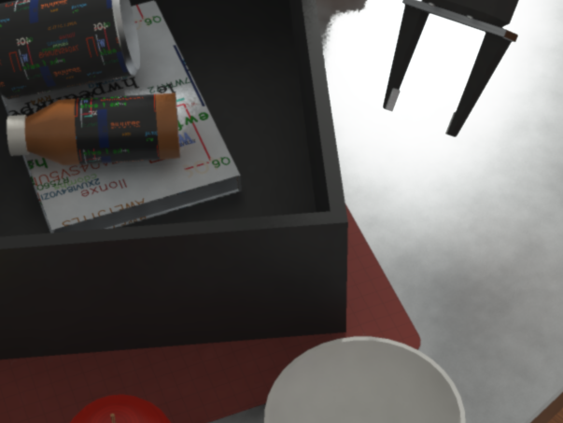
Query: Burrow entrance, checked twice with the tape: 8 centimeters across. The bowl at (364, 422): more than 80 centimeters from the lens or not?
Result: Yes.
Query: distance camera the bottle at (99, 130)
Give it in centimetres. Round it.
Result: 108
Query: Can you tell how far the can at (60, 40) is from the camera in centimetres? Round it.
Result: 111
